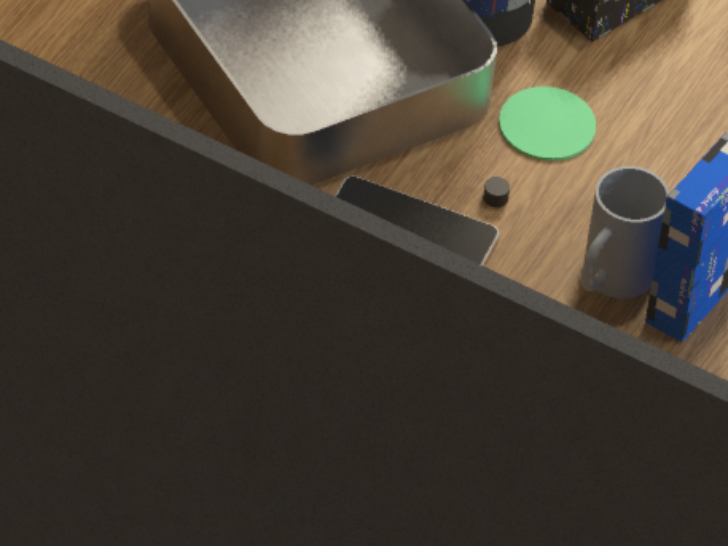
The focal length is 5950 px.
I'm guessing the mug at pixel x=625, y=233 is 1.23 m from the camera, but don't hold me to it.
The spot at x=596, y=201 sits 5.19 m from the camera.
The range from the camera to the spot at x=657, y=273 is 5.18 m.
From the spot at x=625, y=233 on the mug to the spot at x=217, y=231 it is 0.4 m.
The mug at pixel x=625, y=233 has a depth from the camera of 5.18 m.
